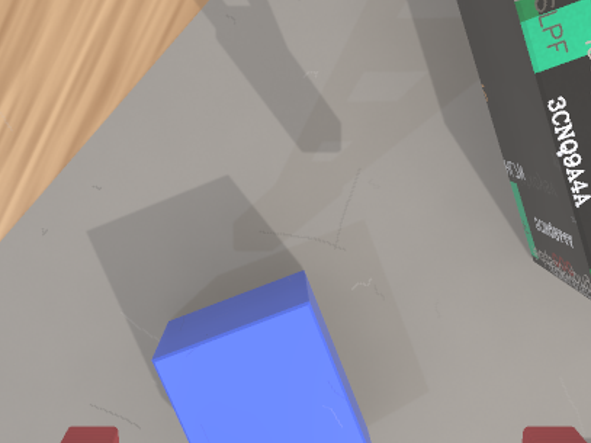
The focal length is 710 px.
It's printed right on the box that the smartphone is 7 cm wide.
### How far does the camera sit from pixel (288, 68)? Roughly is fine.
It's about 19 cm away.

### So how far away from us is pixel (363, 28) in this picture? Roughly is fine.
It's 19 cm away.

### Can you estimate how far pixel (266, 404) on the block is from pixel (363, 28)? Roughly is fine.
It's about 10 cm.

